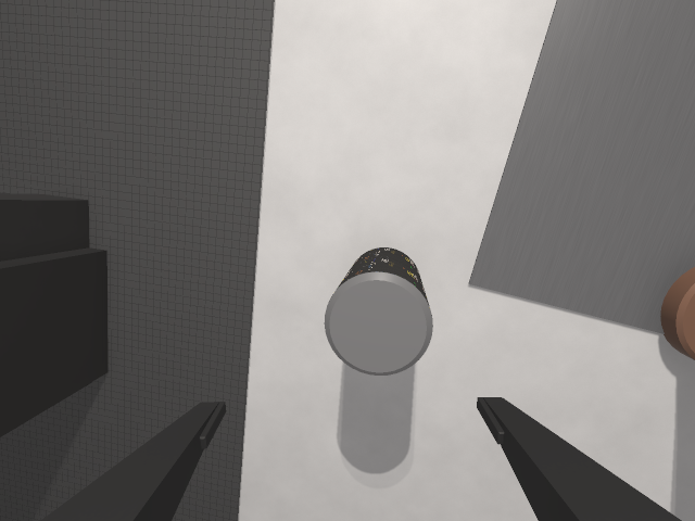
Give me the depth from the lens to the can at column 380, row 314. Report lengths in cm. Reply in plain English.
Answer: About 21.1 cm from the camera.
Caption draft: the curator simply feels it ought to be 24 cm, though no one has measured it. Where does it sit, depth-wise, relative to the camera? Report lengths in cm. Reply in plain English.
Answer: 21.1 cm, roughly.
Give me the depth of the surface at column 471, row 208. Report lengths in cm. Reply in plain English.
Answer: Somewhere near 31 cm.
